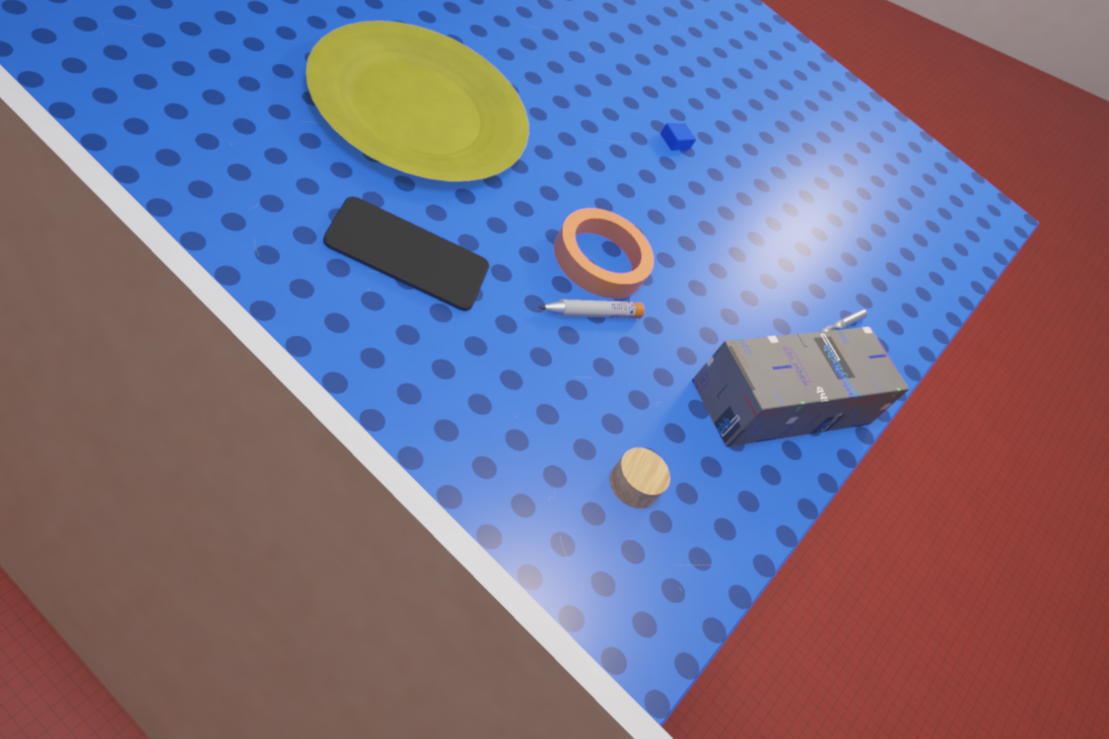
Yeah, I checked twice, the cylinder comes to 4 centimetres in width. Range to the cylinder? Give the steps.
Real span = 4.0 cm (as stated)
Opposite edges: (619, 498), (660, 457)
Apparent span = sqrt((660 - 619)**2 + (498 - 457)**2) = 58 px
Focal length ~ 1060 px
Distance from the camera = focal length * real span / apparent span = 1060 * 4.0 / 58 = 73.1 cm
